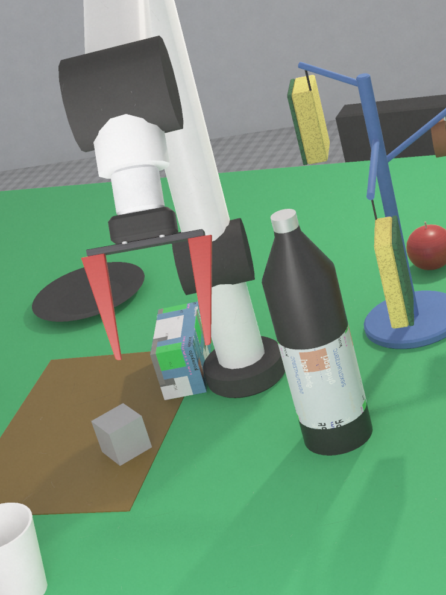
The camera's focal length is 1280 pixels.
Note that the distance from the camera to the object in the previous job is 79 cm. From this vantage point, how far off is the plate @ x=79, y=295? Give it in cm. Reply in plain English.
The camera sees the plate @ x=79, y=295 at a depth of 215 cm.

